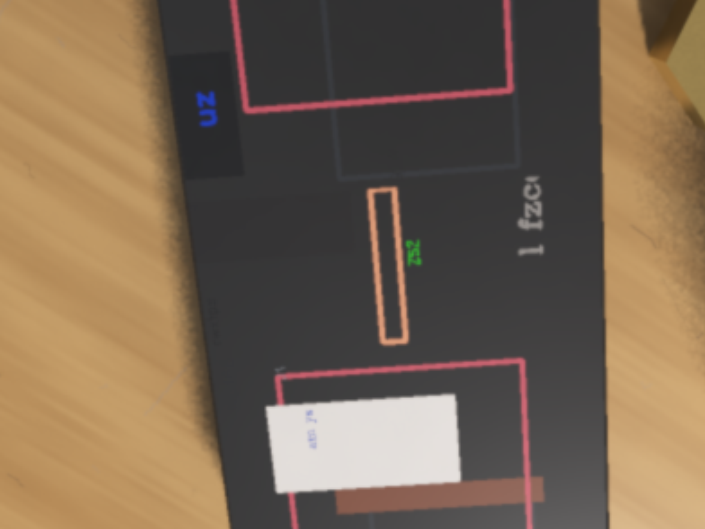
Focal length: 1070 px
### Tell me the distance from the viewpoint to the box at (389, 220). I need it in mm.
205 millimetres

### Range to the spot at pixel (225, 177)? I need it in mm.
205 millimetres

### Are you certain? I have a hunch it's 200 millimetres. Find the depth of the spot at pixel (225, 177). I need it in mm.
205 millimetres

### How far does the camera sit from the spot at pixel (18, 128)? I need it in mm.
243 millimetres

